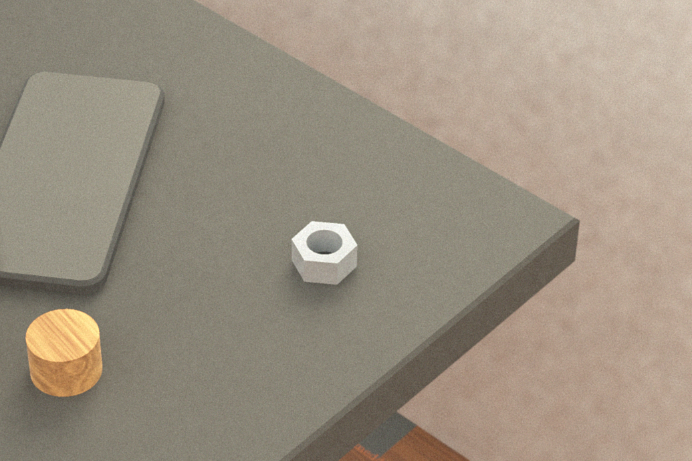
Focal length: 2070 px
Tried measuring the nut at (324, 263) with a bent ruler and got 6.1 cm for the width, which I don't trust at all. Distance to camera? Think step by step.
True size: about 2.9 cm
Edges: (291, 250), (356, 255)
Apparent size = sqrt((356 - 291)^2 + (255 - 250)^2) = 65 px
Depth = focal length * true size / apparent size = 2070 * 2.9 / 65 = 92.4 cm
